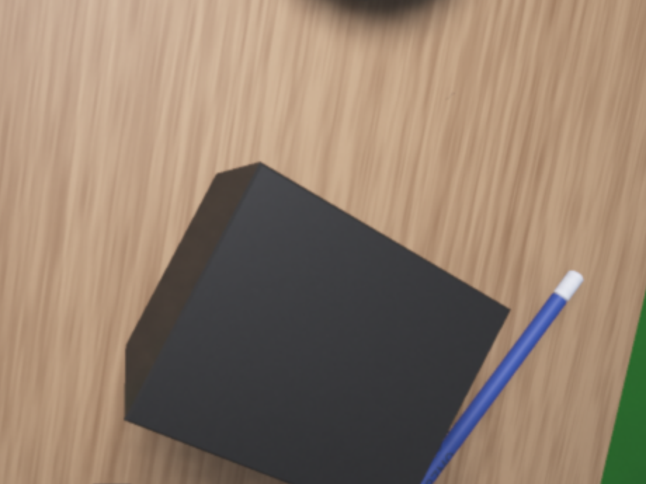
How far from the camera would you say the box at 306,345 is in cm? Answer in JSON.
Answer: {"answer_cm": 16.5}
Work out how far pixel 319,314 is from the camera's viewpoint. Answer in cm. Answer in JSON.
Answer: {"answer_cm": 16.6}
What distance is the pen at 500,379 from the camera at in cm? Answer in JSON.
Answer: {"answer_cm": 27.8}
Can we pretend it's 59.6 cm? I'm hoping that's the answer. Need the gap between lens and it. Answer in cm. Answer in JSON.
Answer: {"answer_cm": 27.8}
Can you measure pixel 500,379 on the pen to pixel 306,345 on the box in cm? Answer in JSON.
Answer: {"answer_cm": 14.6}
